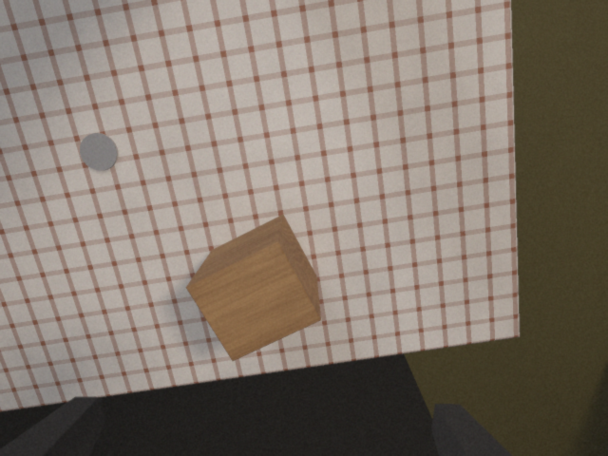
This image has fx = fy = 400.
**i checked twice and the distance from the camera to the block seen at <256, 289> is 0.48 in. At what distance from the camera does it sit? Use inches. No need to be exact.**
I think there's been a mix-up: it looks like 8 in, not 0.48 in.

